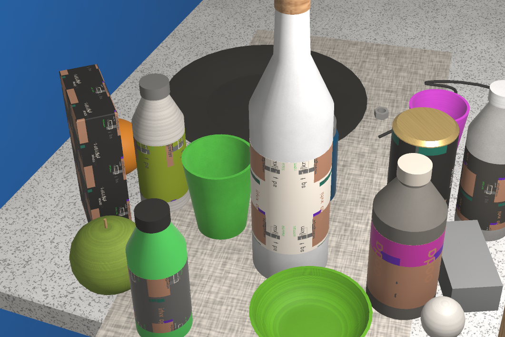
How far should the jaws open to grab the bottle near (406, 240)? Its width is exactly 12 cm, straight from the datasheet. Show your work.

Physical span = 12.0 cm (given)
Answer: 12.0 cm
